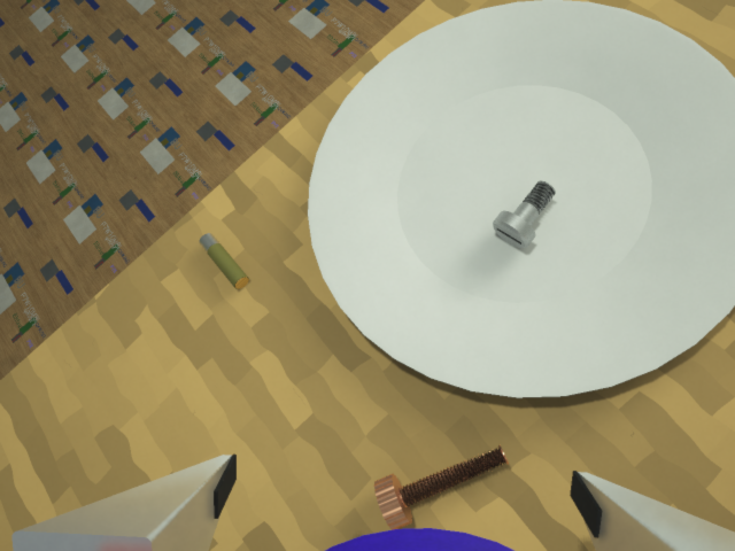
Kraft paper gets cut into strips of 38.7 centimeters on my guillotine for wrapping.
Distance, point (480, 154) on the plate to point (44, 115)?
Roughly 157.2 centimeters

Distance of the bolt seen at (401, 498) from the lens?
Roughly 26.2 centimeters

